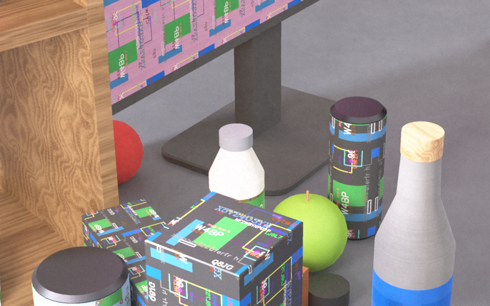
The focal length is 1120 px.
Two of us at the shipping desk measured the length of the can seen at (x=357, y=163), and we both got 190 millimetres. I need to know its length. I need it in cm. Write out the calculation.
True span = 19.0 cm (given)
So the length is 19.0 cm.
